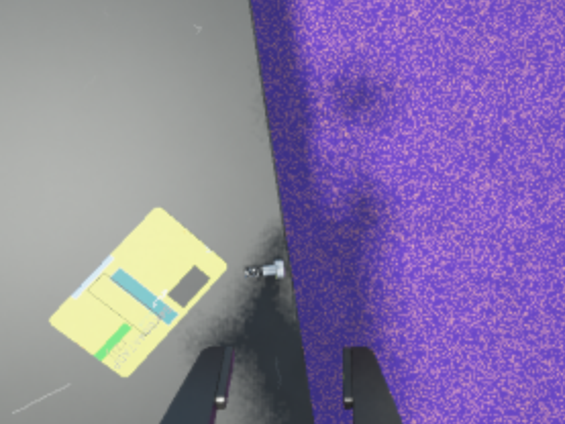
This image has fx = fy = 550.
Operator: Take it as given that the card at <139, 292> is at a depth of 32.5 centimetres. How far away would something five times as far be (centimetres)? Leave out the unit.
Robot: 162.5
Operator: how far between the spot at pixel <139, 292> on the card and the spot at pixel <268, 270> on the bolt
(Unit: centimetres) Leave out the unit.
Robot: 7.4
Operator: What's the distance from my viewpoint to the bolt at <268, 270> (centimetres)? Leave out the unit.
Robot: 32.9
